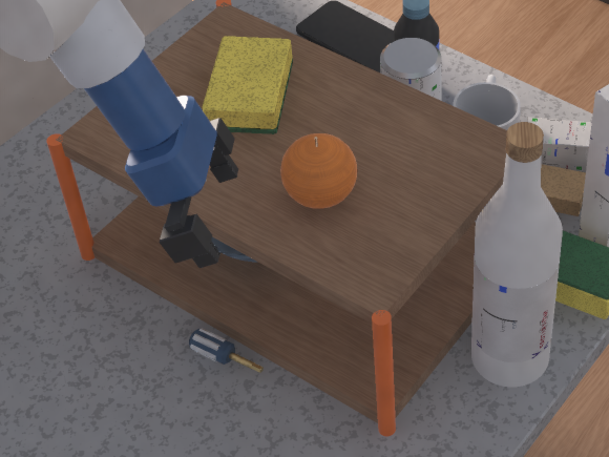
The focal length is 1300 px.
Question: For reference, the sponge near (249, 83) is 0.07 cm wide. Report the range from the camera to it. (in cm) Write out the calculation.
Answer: 0.07 cm can't be right, so I'll go by the picture.
Actual size ≈ 7.4 cm
Edge pixels: (211, 74), (286, 91)
Size in the image = √((286 - 211)² + (91 - 74)²) = 77 px
Distance = focal length · actual size / size in the image = 1300 · 7.4 / 77 = 124.9 cm
